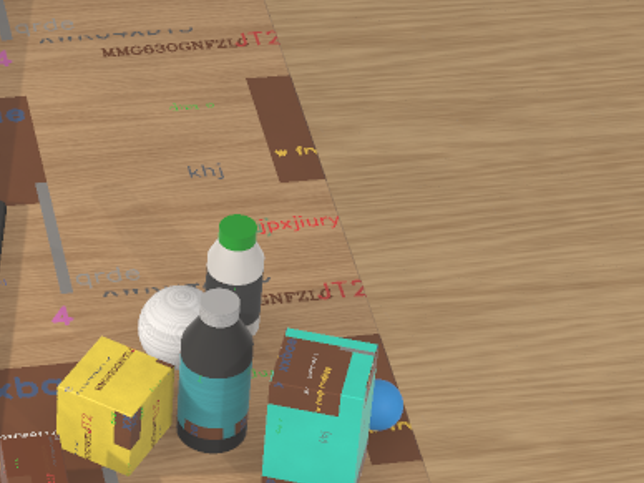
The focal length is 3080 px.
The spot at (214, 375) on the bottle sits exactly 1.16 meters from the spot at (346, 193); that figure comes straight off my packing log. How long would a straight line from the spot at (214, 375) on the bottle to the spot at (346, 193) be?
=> It comes to 1.16 meters.
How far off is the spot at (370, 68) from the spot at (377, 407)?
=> It comes to 1.29 meters.
